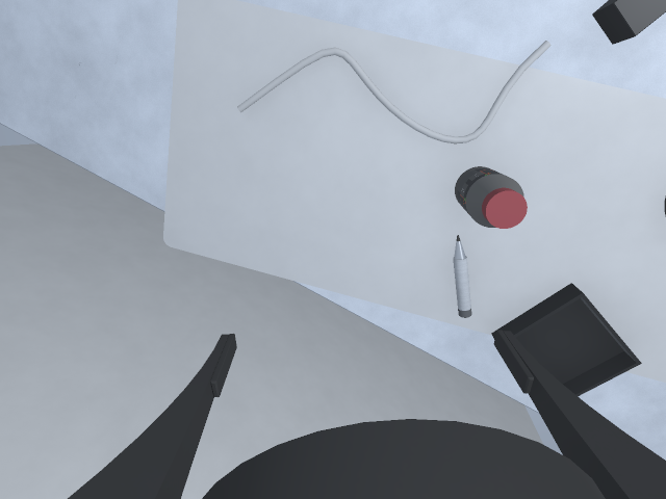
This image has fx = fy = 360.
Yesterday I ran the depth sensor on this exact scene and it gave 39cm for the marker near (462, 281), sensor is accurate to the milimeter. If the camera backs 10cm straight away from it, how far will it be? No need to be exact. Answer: 49cm
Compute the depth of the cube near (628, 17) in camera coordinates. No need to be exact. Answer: 28cm
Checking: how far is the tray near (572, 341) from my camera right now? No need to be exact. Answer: 41cm
